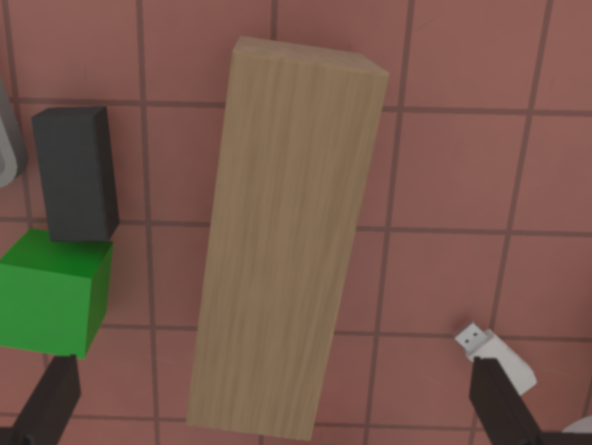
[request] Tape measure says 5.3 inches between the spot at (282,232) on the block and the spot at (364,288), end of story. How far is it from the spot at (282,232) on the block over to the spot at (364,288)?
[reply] As the crow flies, the spot at (282,232) on the block to the spot at (364,288) is 5.3 inches.
